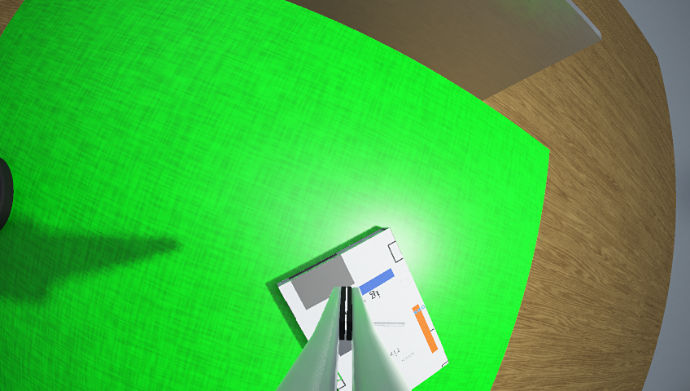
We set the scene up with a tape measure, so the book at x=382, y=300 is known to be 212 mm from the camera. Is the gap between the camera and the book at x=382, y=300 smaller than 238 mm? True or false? True.
